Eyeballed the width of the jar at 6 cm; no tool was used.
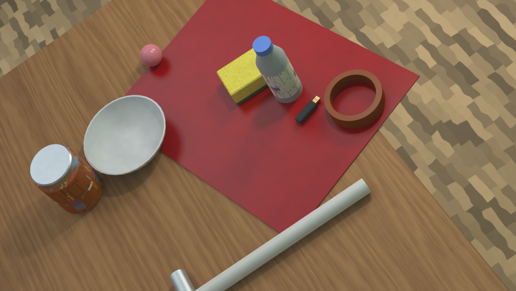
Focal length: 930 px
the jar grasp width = 8 cm
